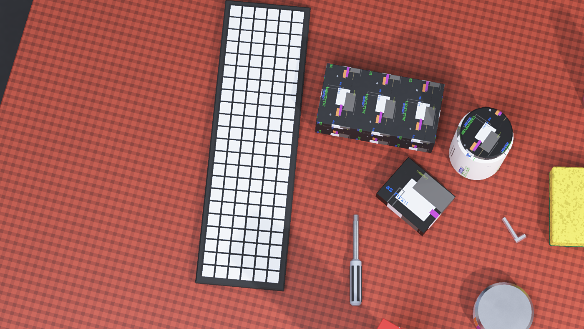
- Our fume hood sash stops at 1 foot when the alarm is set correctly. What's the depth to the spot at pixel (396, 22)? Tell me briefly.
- 7.9 feet or so.
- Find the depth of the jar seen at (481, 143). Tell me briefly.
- Maybe 7.3 feet.
